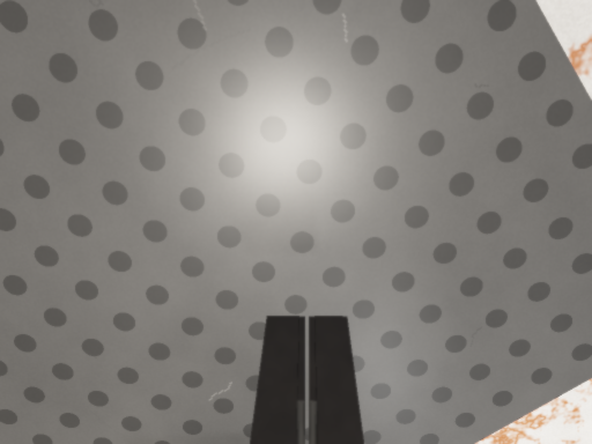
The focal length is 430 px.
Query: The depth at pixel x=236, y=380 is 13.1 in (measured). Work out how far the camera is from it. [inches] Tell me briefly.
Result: The depth is 13.1 in.
